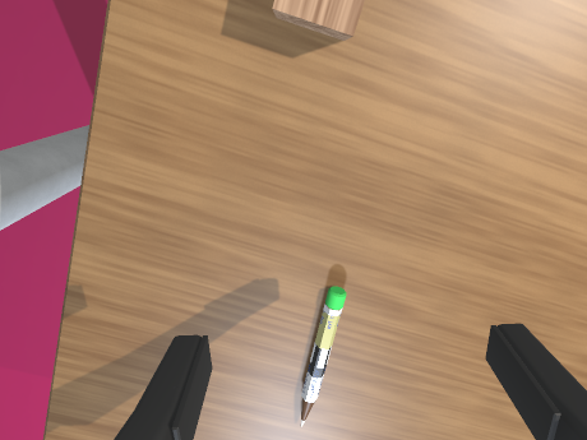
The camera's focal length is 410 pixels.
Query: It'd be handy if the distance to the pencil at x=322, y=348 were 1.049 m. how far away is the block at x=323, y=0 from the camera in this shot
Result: The distance from the camera to the block at x=323, y=0 is 0.143 m.
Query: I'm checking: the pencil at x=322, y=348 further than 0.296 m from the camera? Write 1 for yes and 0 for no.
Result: 0
